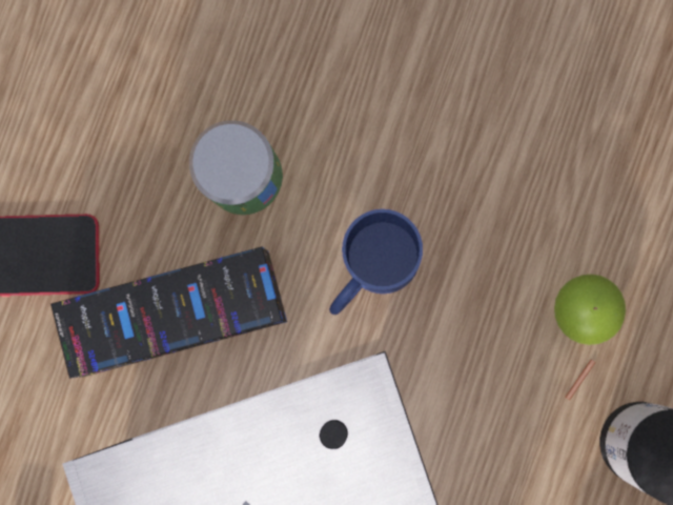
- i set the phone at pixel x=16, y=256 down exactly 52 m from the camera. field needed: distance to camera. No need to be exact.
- That 52 m doesn't fit this picture. I'd estimate 52 inches.
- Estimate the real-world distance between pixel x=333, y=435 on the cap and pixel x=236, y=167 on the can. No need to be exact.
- 11 inches.
